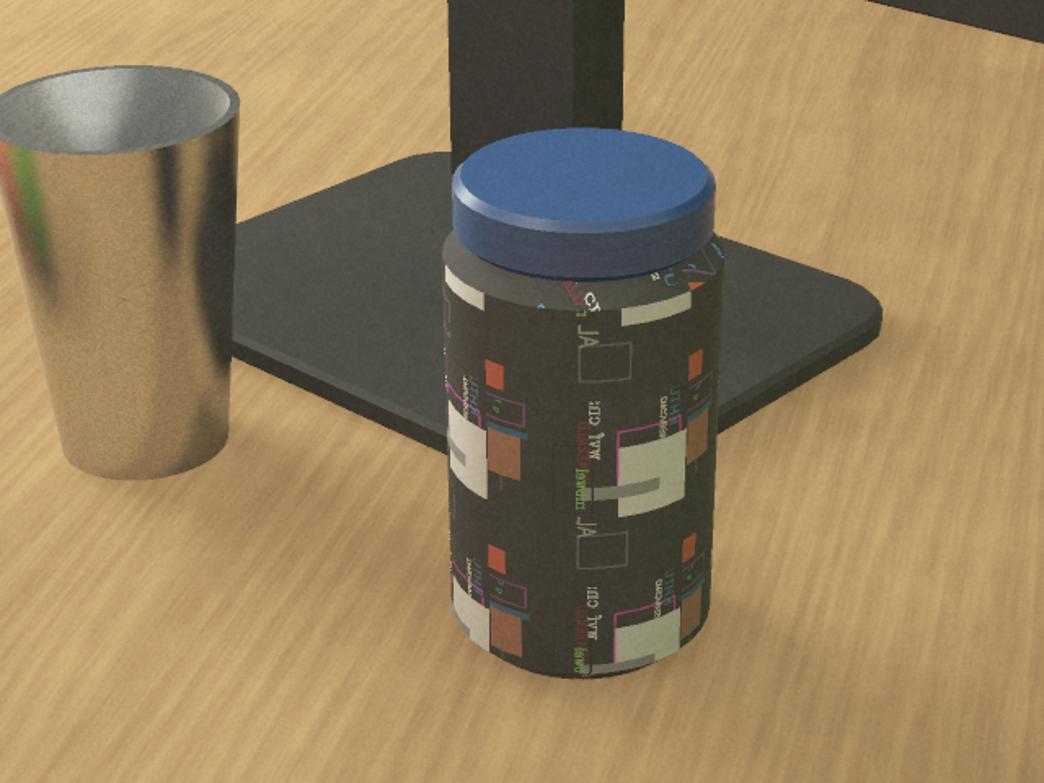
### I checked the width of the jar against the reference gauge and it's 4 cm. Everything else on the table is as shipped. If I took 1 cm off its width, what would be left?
3 cm

